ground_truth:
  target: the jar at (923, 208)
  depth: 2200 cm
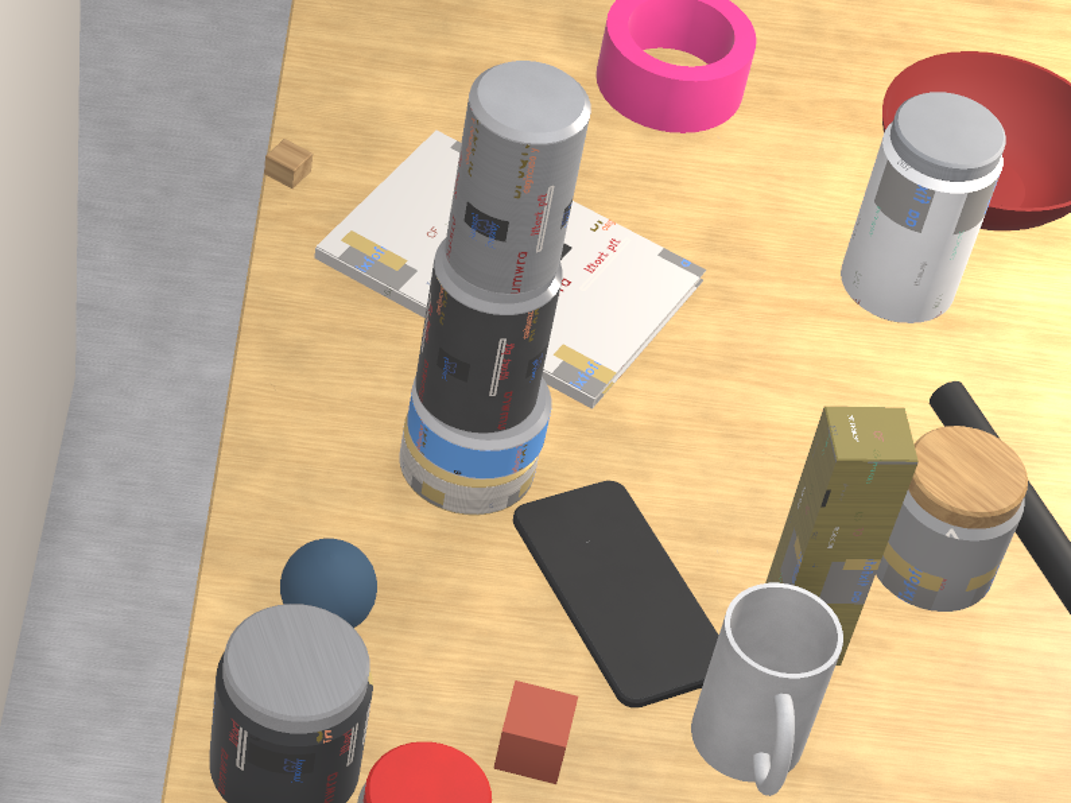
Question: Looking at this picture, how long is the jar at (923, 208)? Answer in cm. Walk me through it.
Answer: 2200 cm can't be right, so I'll go by the picture.
Depth ≈ 173.6 cm
Opposite edges: (886, 319), (961, 96)
Apparent size = √((961 - 886)² + (319 - 96)²) = 235 px
Focal length ≈ 2670 px
True size = depth · apparent size / focal length = 173.6 · 235 / 2670 = 15.3 cm
